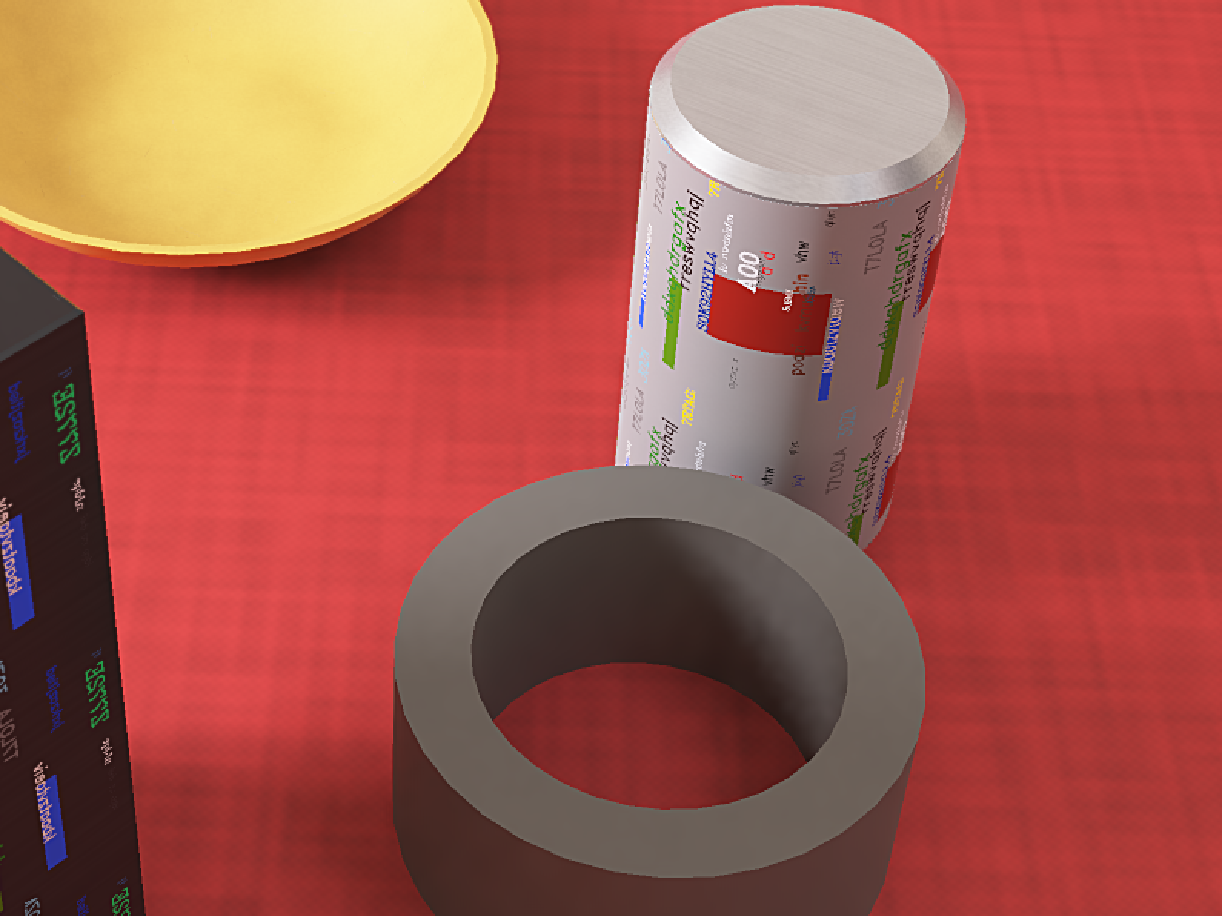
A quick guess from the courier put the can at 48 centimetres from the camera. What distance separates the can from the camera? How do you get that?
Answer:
Actual size ≈ 6.4 cm
Endpoints: (637, 237), (931, 295)
Size in pixels = √((931 − 637)² + (295 − 237)²) = 300 px
Focal length ≈ 2600 px
Depth = focal length × actual size / size in pixels = 2600 × 6.4 / 300 = 55.5 cm
